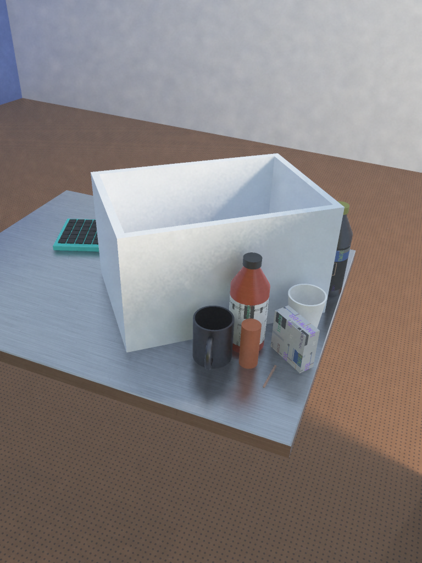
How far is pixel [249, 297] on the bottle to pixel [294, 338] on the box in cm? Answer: 10 centimeters.
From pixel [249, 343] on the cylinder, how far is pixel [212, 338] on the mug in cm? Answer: 6.1 centimeters.
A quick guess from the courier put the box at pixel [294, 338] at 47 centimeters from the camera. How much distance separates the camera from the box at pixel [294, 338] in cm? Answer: 83.4 centimeters.
